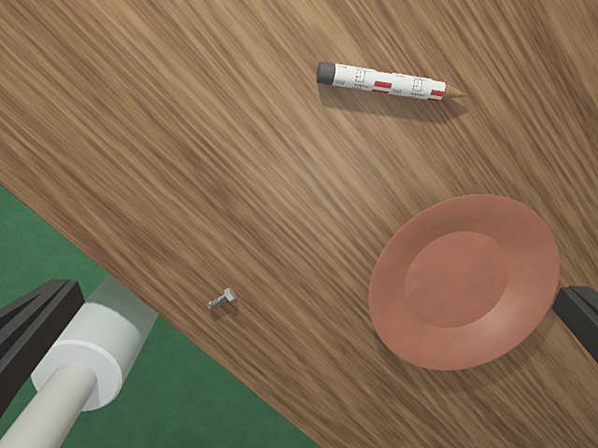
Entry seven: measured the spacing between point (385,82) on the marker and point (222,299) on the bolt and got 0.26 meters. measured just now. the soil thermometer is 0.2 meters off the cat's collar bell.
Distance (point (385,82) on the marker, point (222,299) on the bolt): 0.26 meters
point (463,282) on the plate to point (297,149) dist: 0.23 meters
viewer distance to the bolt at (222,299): 0.39 meters
